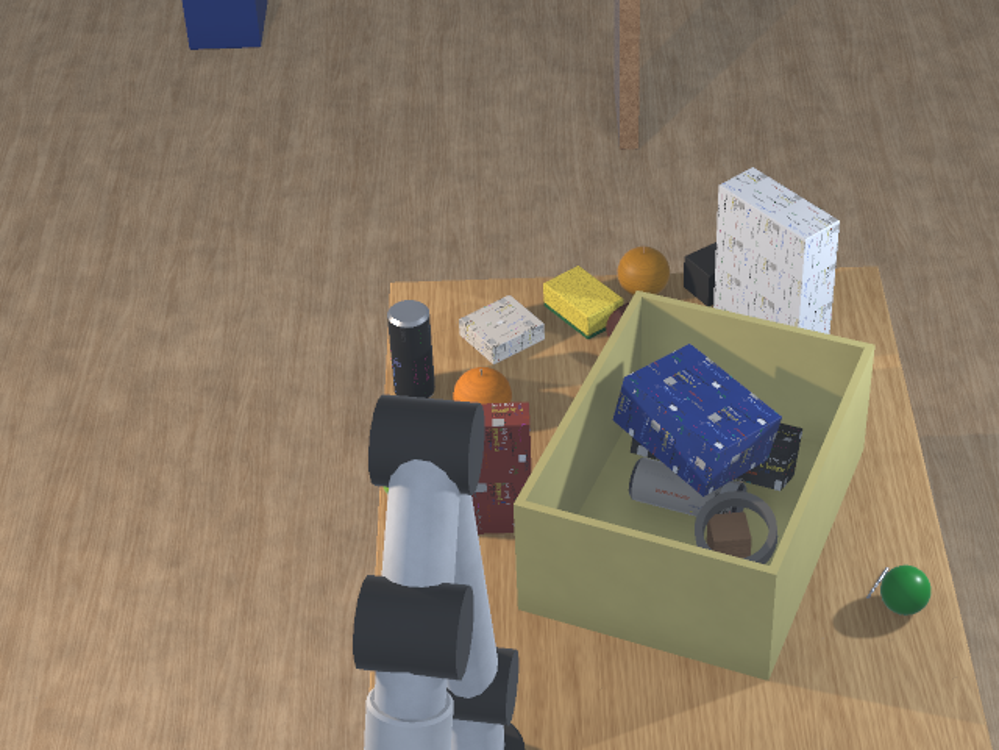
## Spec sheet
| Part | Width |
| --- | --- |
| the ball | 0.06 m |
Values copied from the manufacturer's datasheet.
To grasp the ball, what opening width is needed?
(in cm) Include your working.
Actual size = 6.0 cm, as given
No estimate is needed, so the answer is 6.0 cm.
